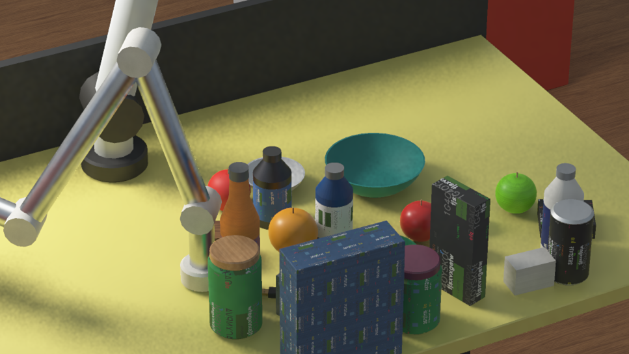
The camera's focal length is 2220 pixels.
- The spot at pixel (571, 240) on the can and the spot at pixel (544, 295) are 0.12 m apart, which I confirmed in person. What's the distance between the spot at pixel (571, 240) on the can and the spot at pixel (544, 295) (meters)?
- 0.12 m
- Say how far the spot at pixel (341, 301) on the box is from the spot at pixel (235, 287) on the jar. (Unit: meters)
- approximately 0.21 m
